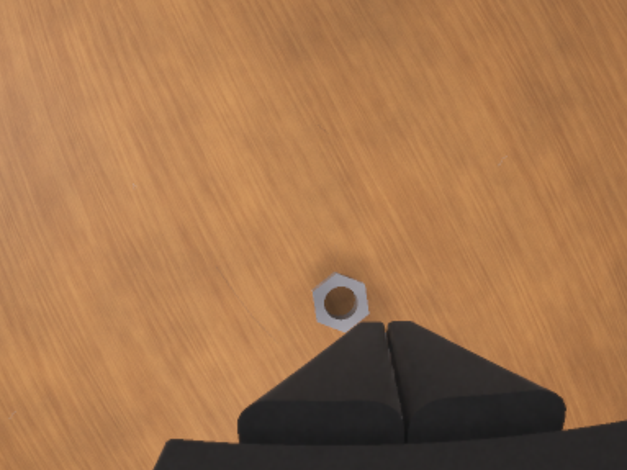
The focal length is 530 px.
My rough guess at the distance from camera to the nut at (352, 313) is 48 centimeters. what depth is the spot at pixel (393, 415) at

~9 centimeters

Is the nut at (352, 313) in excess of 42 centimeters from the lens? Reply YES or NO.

NO

